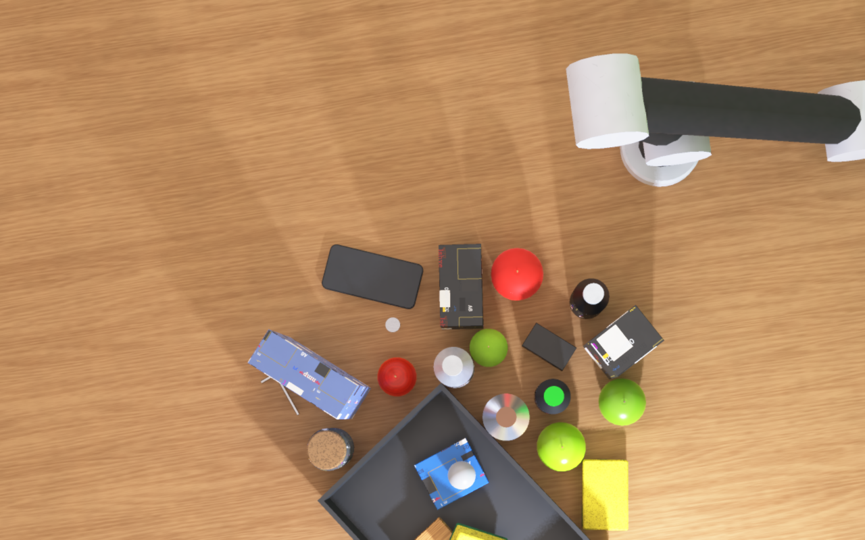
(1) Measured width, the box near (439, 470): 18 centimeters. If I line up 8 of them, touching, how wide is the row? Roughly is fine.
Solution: 144 centimeters
